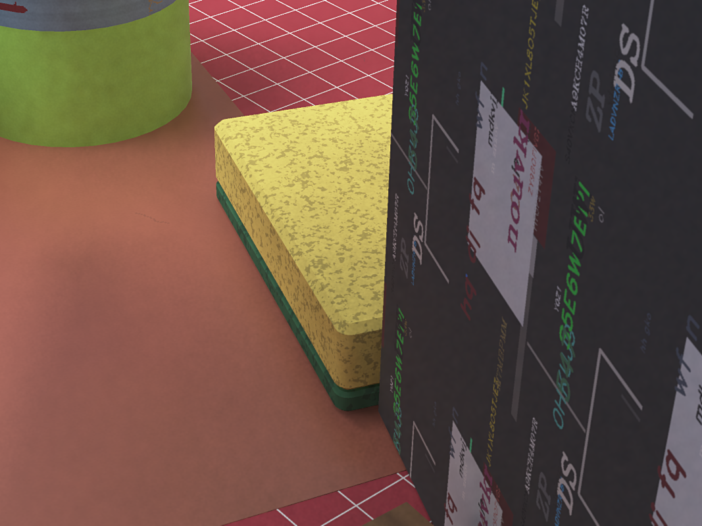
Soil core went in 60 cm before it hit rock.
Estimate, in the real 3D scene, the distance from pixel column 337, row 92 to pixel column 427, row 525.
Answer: roughly 24 cm
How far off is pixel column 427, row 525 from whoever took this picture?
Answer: roughly 29 cm
